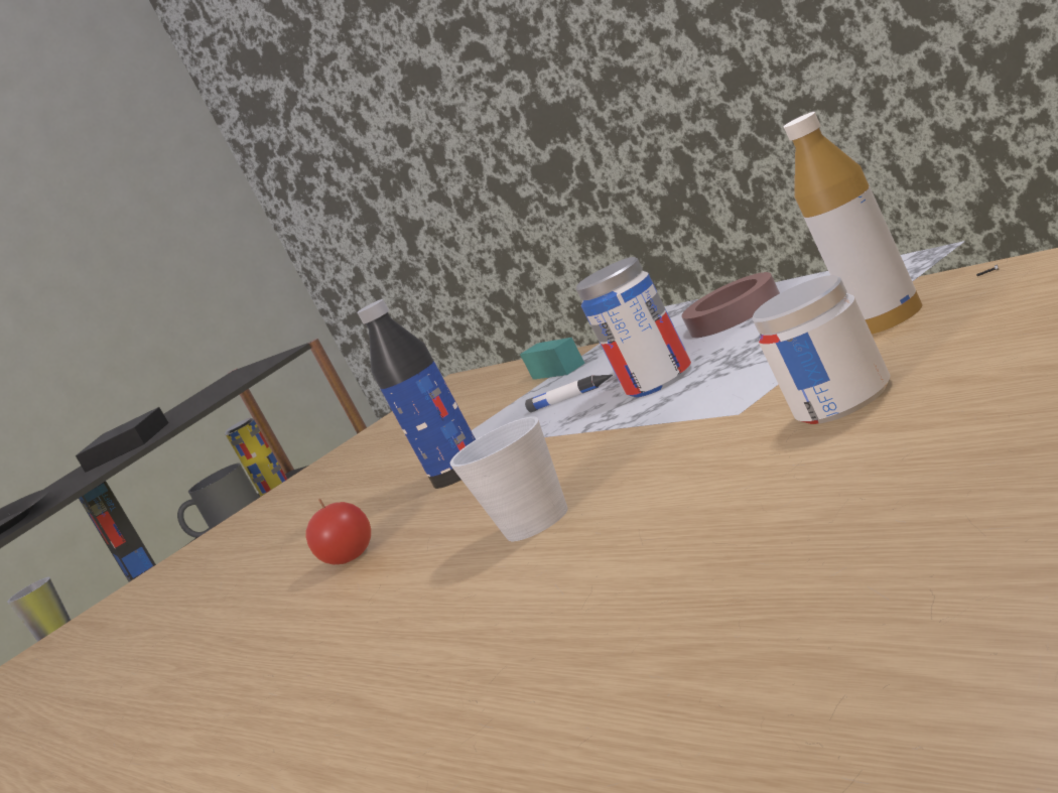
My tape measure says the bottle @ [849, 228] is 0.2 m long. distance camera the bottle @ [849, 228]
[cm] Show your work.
Actual span = 20.0 cm (given)
Opposite edges: (798, 118), (893, 325)
Span in the image = √((893 - 798)² + (325 - 118)²) = 228 px
Focal length ≈ 1550 px
Depth = focal length × actual span / span in the image = 1550 × 20.0 / 228 = 136.0 cm
